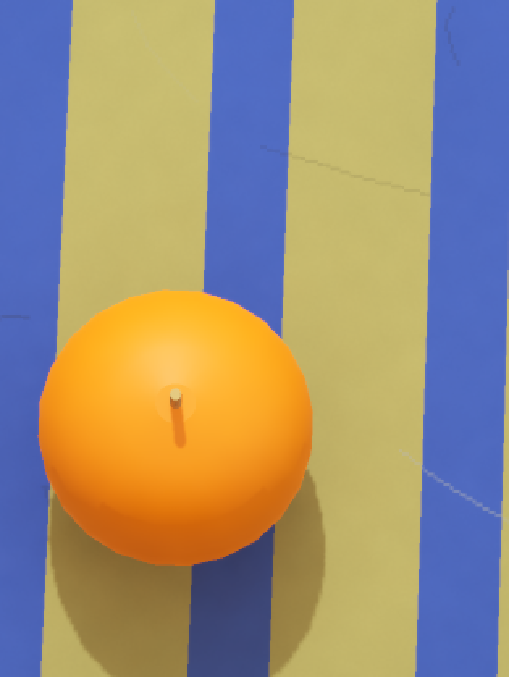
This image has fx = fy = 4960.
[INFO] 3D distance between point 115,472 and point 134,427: 0.011 m
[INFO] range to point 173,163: 1.145 m
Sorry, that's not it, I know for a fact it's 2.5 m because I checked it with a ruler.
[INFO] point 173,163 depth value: 2.5 m
